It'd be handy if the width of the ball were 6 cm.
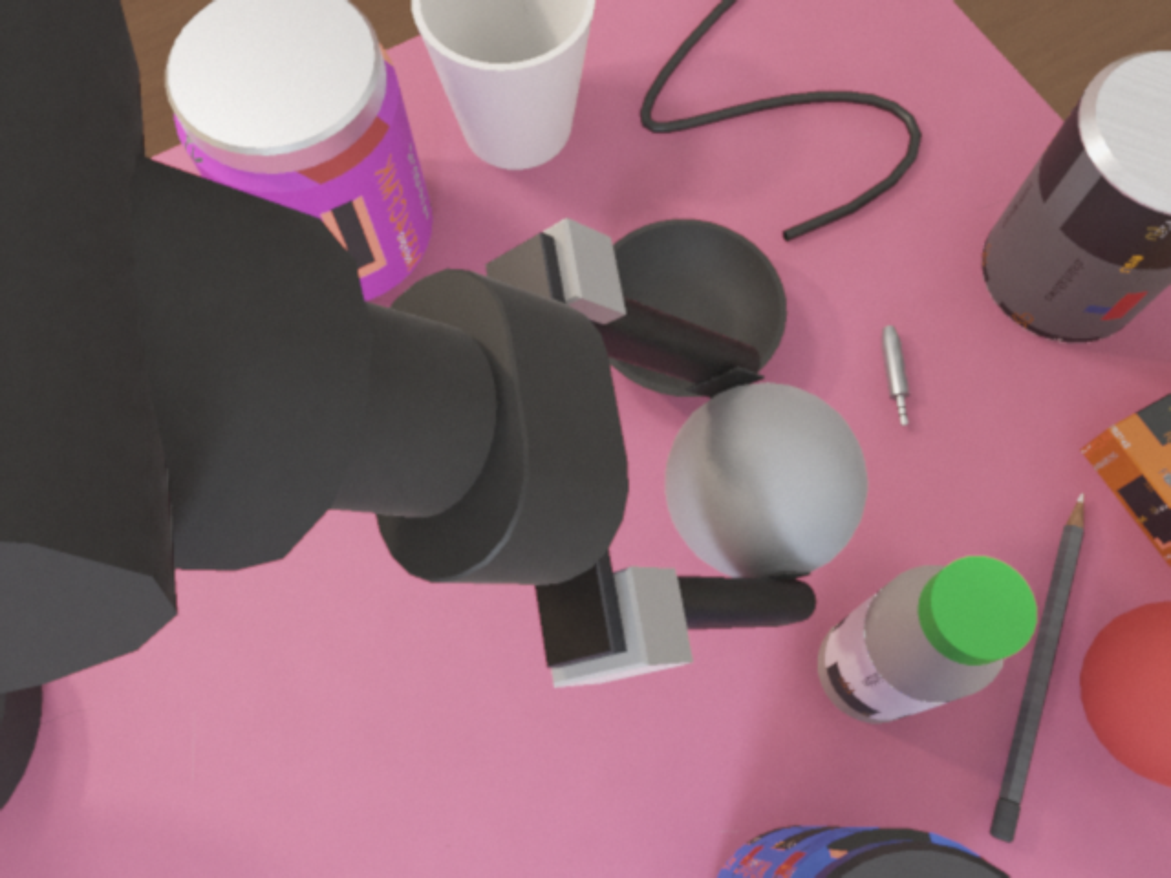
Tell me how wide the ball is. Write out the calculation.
Depth ≈ 32.3 cm
Edges: (667, 489), (865, 469)
Size in the image = √((865 − 667)² + (489 − 469)²) = 199 px
Focal length ≈ 1010 px
Physical size = depth × size in the image ÷ focal length = 32.3 × 199 ÷ 1010 = 6.4 cm
